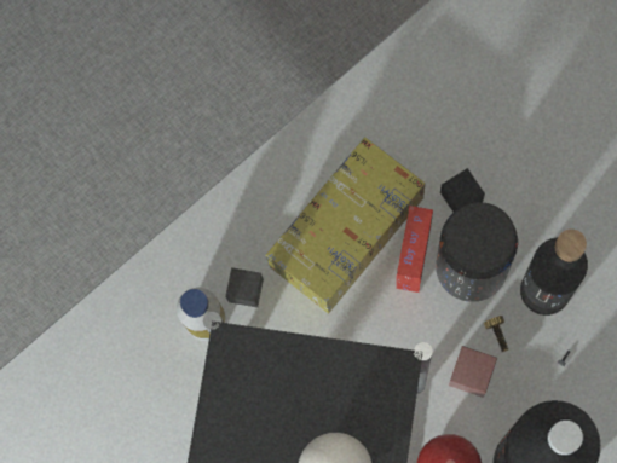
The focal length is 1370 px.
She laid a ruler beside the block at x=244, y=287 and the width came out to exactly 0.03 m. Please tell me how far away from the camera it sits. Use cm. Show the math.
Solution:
Actual span = 3.0 cm (your figure)
Opposite edges: (227, 284), (261, 290)
Span in the image = √((261 − 227)² + (290 − 284)²) = 35 px
Depth = focal length × actual span / span in the image = 1370 × 3.0 / 35 = 117.4 cm
